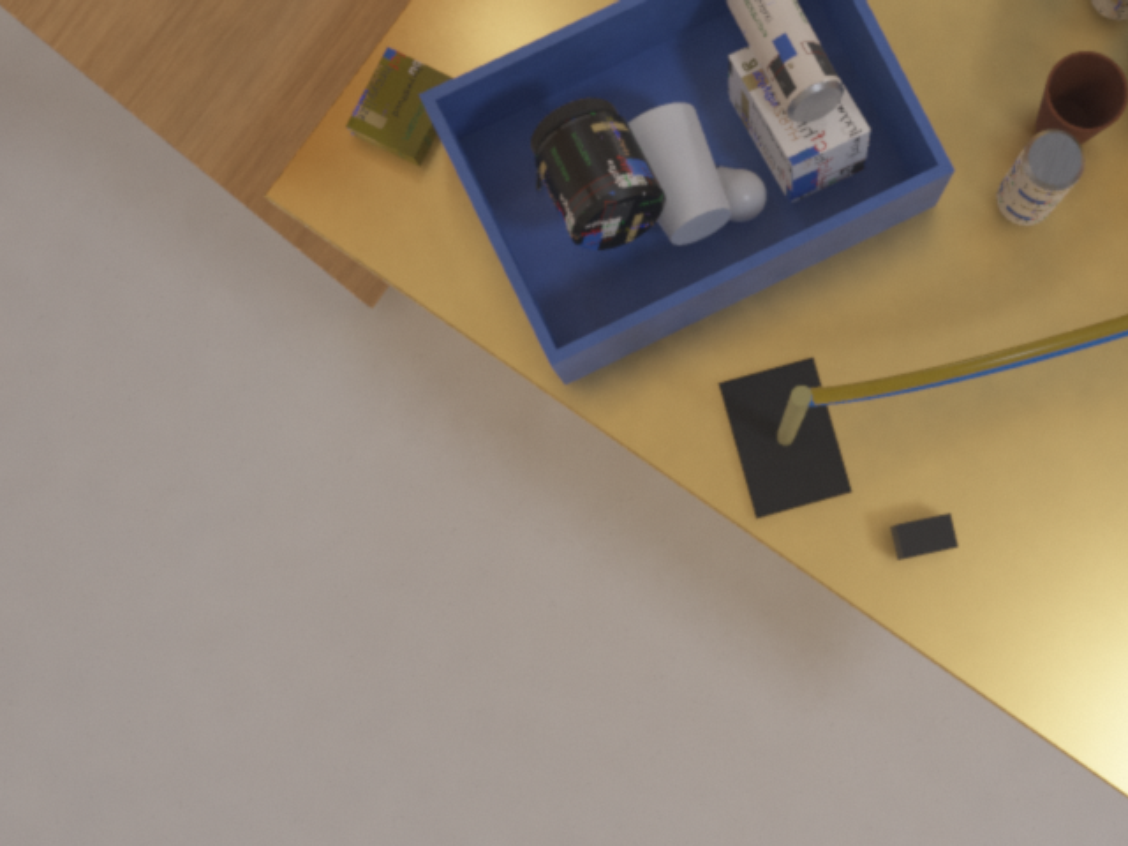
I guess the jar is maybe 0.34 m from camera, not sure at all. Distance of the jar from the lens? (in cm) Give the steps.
Physical size ~ 12.3 cm
Edge pixels: (563, 107), (630, 241)
Size in pixels = sqrt((630 - 563)**2 + (241 - 107)**2) = 150 px
Focal length ~ 1560 px
Depth = focal length * physical size / size in pixels = 1560 * 12.3 / 150 = 127.9 cm
